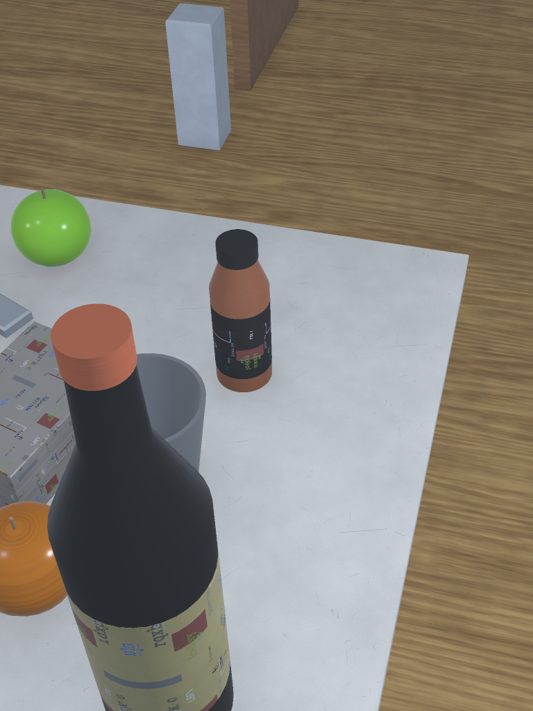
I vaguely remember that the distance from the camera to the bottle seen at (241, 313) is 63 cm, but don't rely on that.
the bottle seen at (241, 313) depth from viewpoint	67.7 cm
